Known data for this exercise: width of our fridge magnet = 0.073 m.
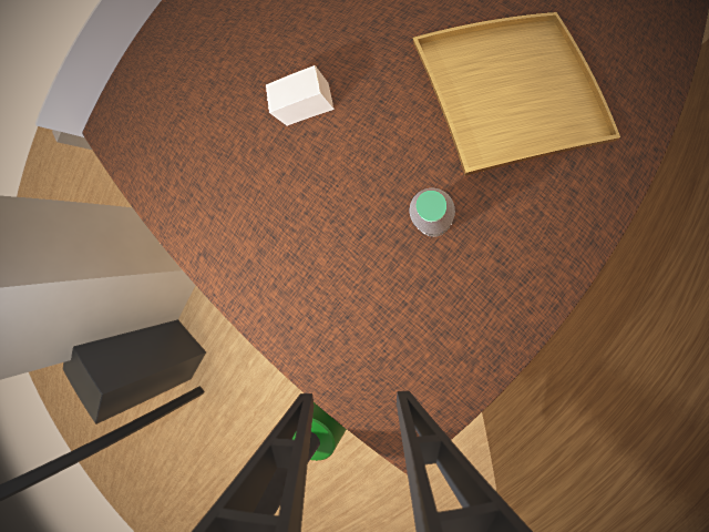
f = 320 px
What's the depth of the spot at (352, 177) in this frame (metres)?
0.456 m
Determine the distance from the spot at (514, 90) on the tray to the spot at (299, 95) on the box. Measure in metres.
0.313 m
